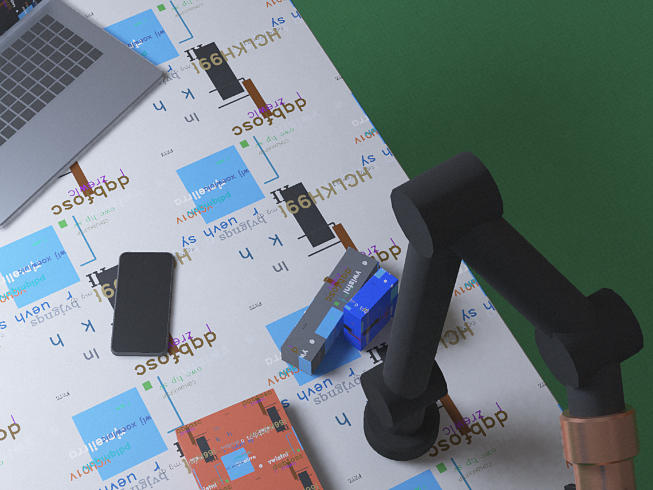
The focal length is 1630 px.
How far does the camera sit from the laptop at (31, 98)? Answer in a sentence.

Measured from the camera, the laptop at (31, 98) is 2.24 m away.

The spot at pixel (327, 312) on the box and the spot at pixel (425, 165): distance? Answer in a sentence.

The distance from the spot at pixel (327, 312) on the box to the spot at pixel (425, 165) is 1.22 m.

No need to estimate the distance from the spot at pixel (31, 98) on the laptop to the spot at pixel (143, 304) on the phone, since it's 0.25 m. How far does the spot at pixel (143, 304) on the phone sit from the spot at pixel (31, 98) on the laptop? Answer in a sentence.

Taking depth into account, the spot at pixel (31, 98) on the laptop and the spot at pixel (143, 304) on the phone are 0.25 m apart.

